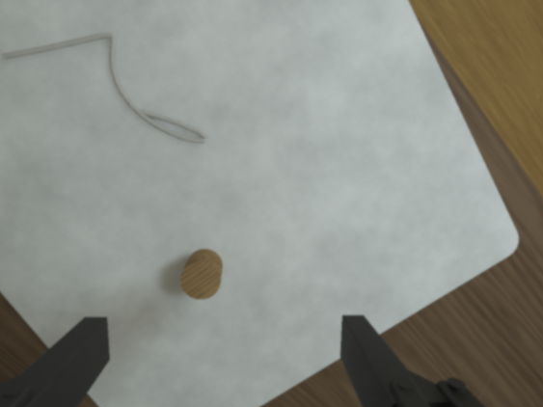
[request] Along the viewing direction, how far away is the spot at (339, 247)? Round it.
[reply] 0.3 metres
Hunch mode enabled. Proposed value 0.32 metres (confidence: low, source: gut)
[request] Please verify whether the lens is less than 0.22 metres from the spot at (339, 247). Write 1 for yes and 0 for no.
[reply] 0
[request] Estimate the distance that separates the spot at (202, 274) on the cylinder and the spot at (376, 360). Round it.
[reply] 0.17 metres
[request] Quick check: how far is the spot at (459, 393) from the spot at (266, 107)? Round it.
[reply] 0.23 metres
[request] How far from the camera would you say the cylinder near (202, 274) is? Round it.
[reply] 0.26 metres
